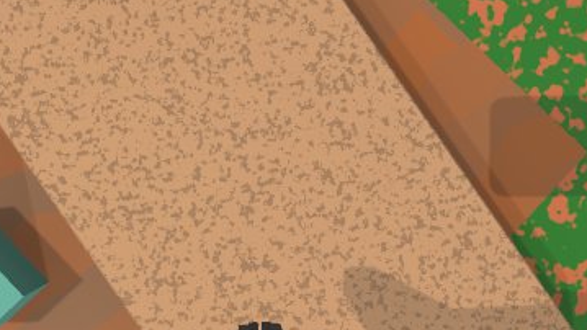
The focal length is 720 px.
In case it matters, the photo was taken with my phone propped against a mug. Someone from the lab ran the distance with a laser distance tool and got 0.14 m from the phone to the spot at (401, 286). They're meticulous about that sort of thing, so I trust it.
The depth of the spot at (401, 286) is 0.14 m.
